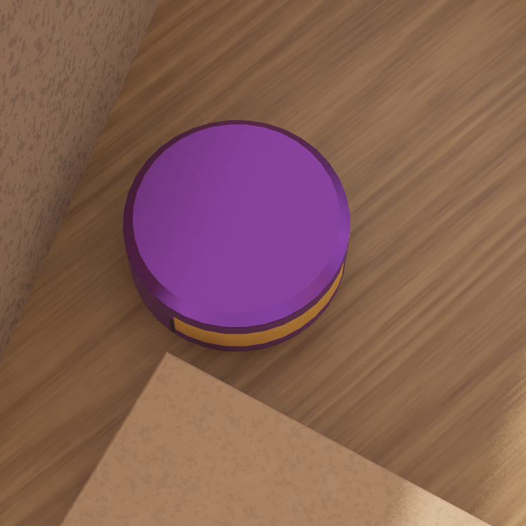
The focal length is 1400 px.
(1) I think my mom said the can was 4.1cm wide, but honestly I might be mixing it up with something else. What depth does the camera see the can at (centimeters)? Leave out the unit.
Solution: 51.7
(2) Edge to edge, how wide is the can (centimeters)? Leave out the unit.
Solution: 8.3
